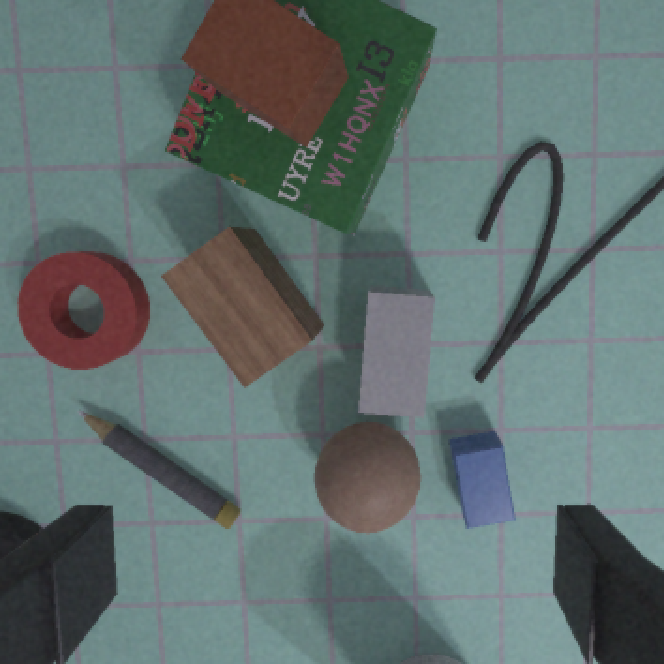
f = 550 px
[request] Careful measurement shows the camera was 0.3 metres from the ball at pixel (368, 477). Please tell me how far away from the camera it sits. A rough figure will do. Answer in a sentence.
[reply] The camera is 0.3 metres from the ball at pixel (368, 477).
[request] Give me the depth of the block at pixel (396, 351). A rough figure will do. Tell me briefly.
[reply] 0.3 metres from the camera.
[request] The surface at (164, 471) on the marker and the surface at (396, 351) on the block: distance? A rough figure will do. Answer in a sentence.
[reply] It comes to 0.17 metres.
